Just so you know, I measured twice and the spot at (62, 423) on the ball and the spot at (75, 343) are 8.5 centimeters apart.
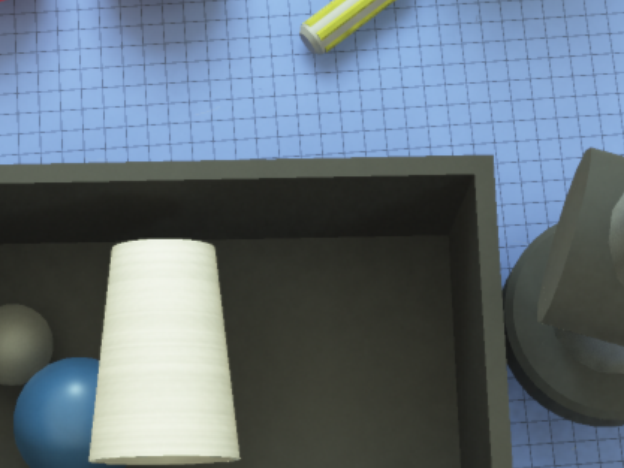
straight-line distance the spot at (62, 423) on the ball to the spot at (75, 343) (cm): 8.5
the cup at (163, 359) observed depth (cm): 77.6
